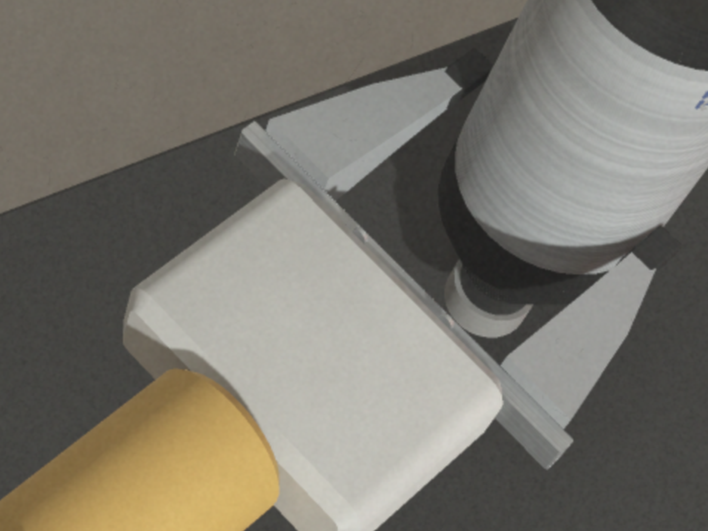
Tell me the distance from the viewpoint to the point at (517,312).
approx. 63.1 centimeters
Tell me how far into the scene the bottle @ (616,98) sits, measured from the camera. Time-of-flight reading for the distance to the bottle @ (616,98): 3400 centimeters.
About 48.2 centimeters, going by the photo. Is 3400 centimeters a typo?
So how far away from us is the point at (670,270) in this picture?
approx. 67.2 centimeters
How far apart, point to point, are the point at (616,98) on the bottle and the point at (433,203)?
approx. 20.6 centimeters
